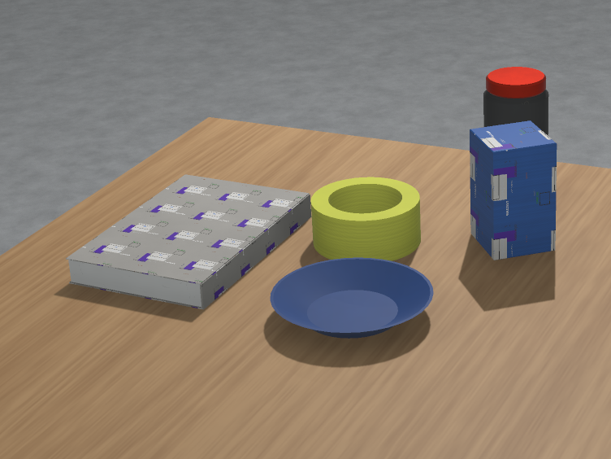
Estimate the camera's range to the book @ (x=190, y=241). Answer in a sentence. It's roughly 1.5 meters from the lens.
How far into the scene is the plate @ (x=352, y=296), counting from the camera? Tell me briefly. 1.42 meters from the camera.
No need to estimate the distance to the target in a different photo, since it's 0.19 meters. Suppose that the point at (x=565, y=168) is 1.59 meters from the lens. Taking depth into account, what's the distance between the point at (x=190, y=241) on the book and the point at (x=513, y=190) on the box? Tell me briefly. Straight line: 0.31 meters.
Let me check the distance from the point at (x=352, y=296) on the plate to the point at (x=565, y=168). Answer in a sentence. I get 0.37 meters.
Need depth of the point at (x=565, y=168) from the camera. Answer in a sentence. It's 1.59 meters away.
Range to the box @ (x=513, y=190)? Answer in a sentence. That's 1.37 meters.
